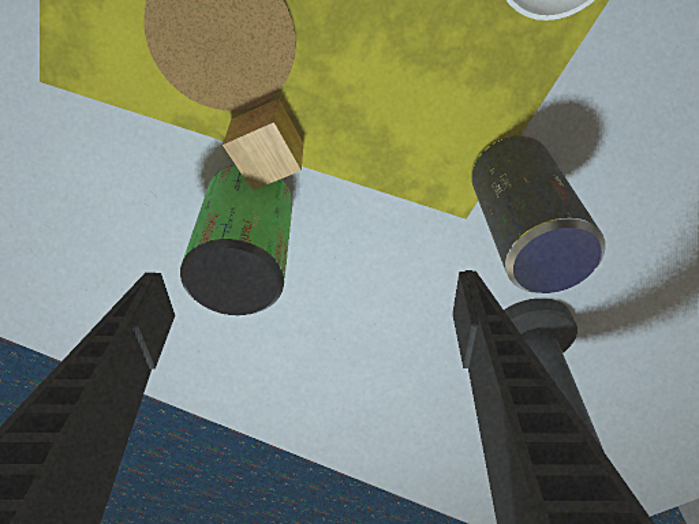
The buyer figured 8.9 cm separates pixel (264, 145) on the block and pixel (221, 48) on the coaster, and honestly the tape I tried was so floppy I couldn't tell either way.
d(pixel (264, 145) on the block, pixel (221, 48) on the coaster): 7.3 cm
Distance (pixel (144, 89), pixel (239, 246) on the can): 14.8 cm
